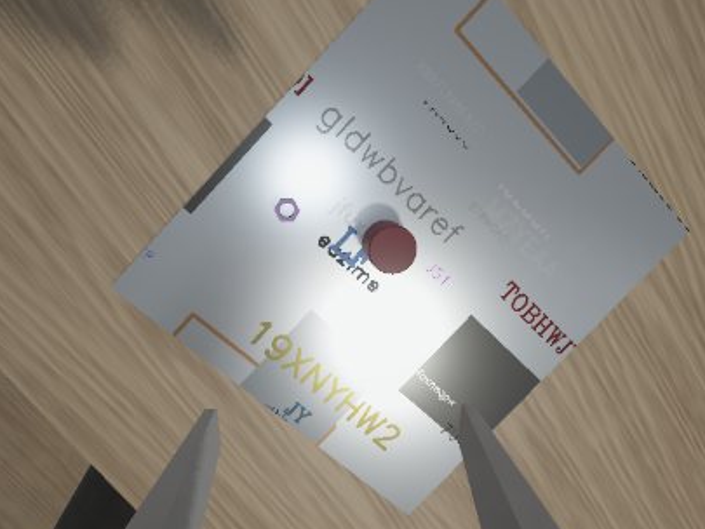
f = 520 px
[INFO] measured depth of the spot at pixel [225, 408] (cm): 40.5
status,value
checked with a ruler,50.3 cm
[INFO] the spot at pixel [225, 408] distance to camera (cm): 50.3
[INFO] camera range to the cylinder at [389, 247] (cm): 45.3
